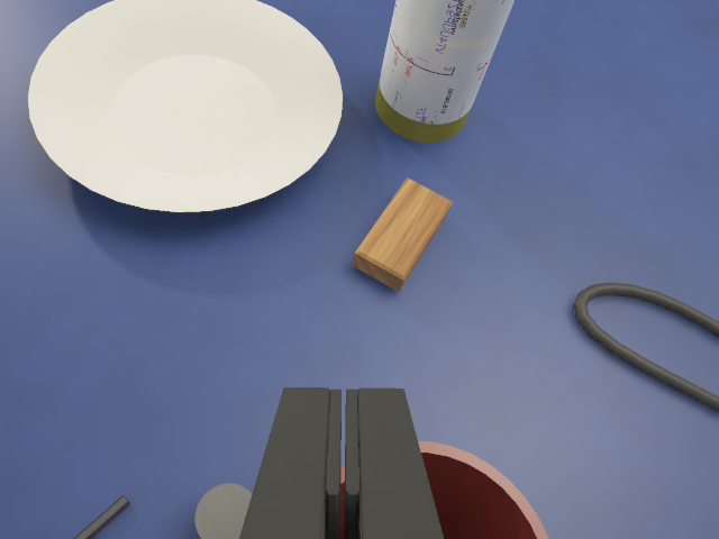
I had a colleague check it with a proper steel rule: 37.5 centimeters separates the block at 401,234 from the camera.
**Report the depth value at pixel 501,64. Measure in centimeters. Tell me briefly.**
49 centimeters from the camera.

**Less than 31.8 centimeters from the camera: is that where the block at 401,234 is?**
Nope.

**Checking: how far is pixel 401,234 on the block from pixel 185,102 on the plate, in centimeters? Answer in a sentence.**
It comes to 17.8 centimeters.

